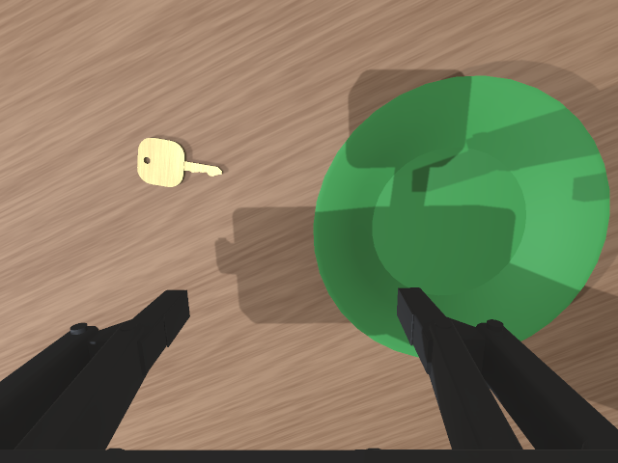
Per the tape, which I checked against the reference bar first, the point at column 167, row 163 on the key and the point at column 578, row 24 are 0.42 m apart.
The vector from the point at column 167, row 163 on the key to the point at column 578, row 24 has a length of 0.42 m.
